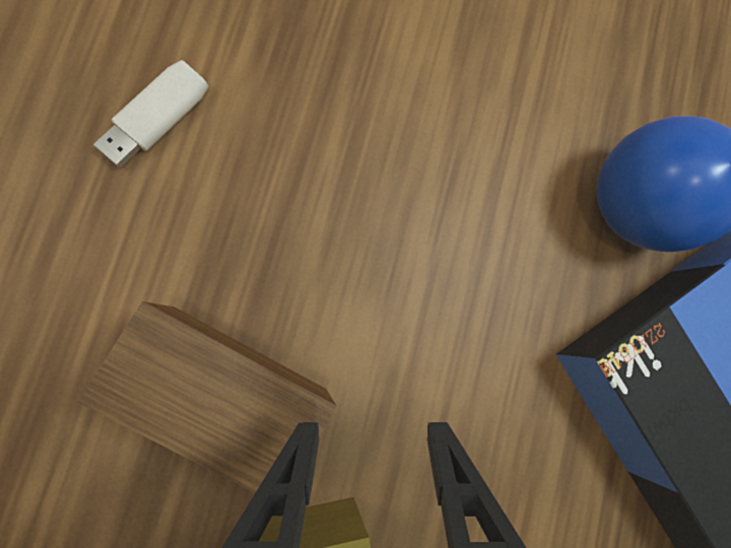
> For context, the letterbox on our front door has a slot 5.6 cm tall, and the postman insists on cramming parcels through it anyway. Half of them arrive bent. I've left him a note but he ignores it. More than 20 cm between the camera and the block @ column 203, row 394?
No
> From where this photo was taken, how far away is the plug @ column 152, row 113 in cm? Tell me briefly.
18.8 cm.
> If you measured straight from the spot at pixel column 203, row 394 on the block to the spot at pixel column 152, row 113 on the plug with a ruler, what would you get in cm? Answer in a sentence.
It's about 11.5 cm.
